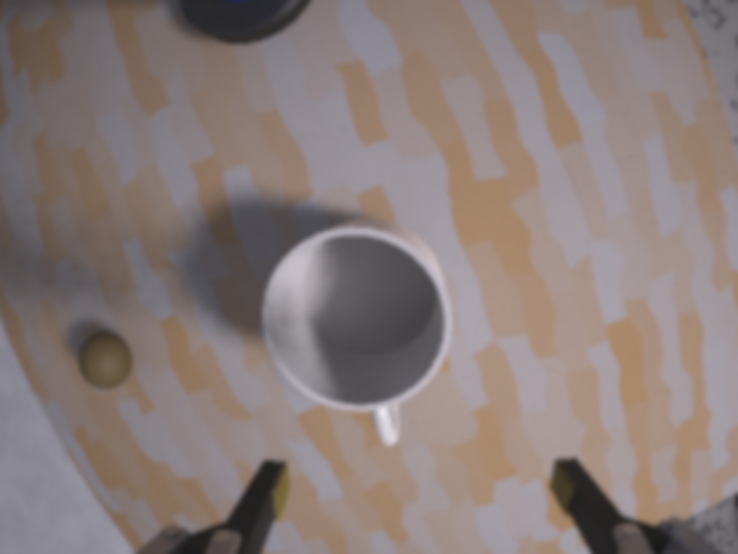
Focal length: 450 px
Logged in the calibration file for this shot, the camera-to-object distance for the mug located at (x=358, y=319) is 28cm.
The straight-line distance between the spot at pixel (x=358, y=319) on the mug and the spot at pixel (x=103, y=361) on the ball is 17.7cm.
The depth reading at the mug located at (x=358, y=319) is 28cm.
